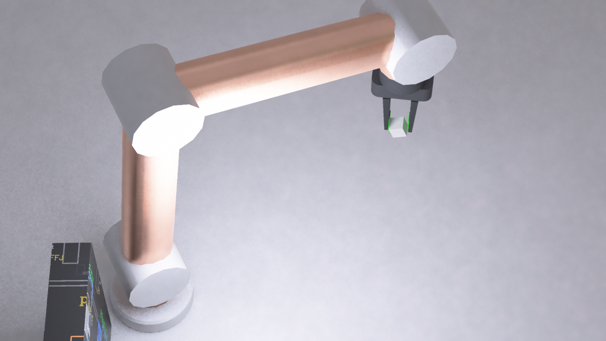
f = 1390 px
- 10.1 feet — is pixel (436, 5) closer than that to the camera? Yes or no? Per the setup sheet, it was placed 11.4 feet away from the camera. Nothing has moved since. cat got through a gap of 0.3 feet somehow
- no
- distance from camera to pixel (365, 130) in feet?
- 10.7 feet
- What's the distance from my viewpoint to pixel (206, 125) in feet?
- 10.7 feet
